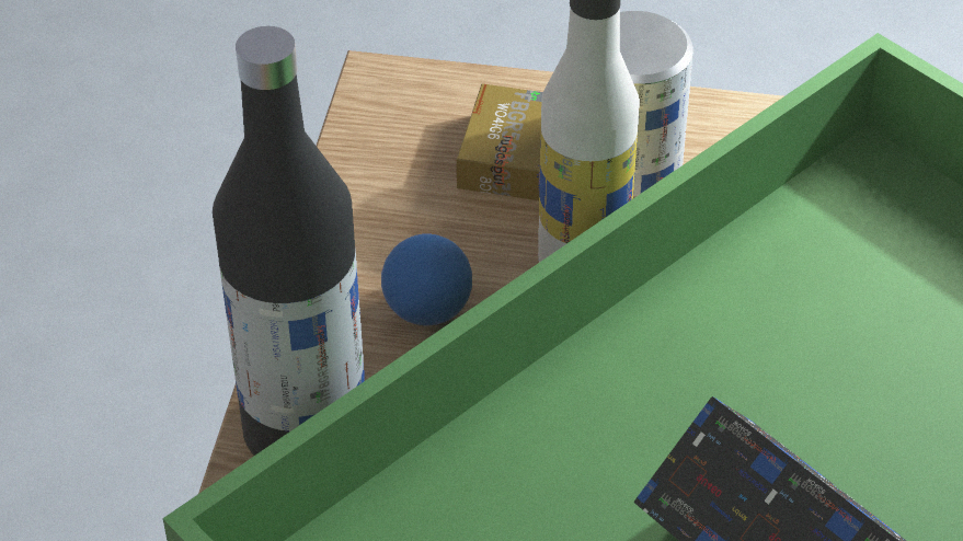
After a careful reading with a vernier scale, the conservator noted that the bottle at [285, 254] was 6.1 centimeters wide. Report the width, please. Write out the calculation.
Real span ≈ 6.1 cm, as given
There's nothing to calculate: the width is 6.1 cm.
